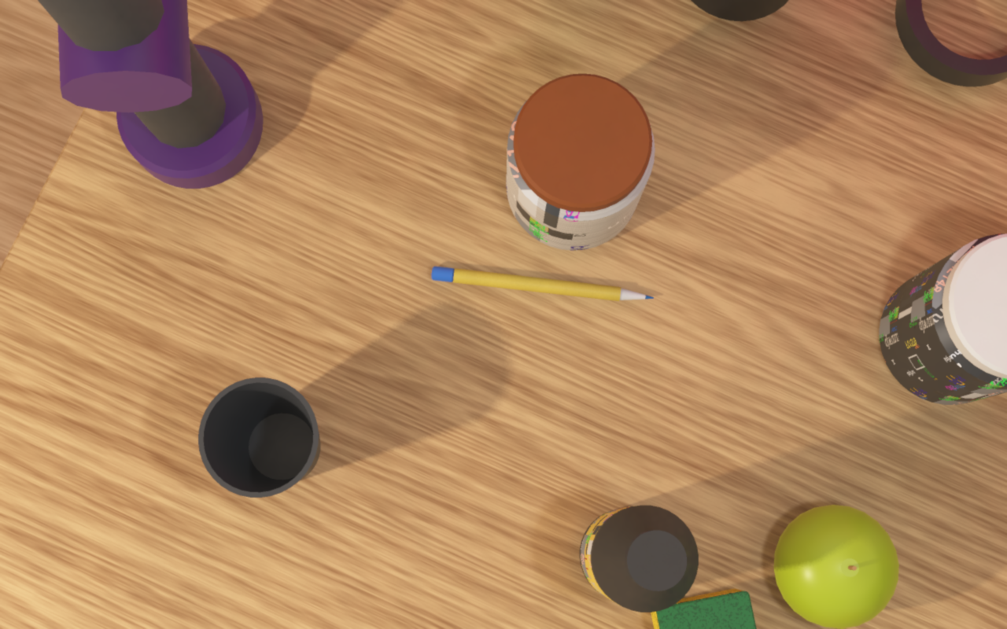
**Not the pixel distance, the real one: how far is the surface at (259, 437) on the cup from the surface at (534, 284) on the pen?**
Approximately 199 mm.

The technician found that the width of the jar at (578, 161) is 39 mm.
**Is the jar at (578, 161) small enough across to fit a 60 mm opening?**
Yes.

